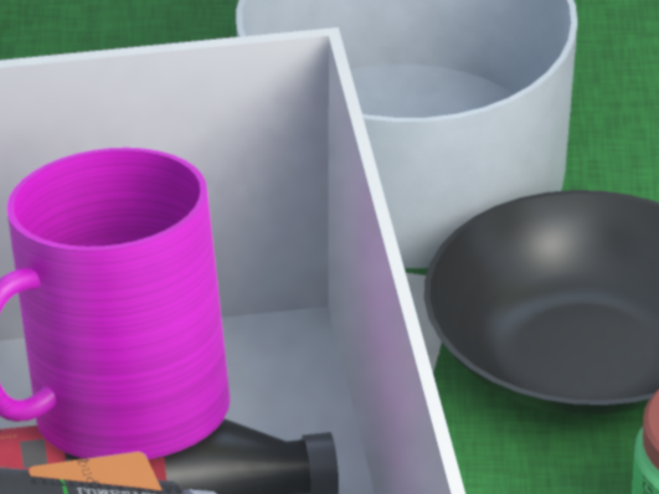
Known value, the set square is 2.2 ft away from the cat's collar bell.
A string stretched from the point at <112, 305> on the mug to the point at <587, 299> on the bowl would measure 1.1 ft.
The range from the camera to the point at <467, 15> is 7.4 ft.
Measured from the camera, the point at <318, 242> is 6.9 ft away.
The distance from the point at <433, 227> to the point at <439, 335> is 0.3 ft.
